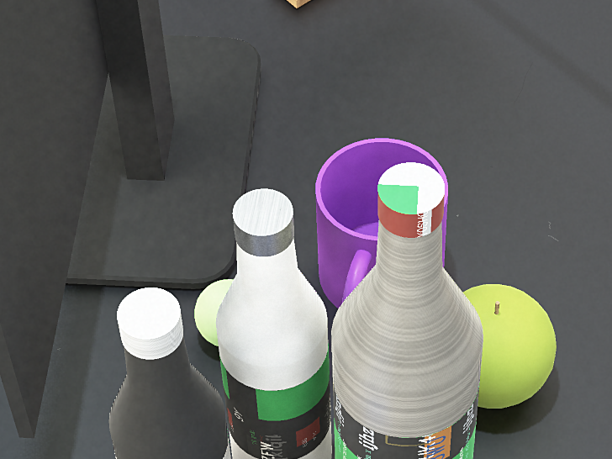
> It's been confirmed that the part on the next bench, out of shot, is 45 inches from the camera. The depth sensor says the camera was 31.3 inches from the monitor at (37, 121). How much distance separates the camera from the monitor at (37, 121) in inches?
31.3 inches
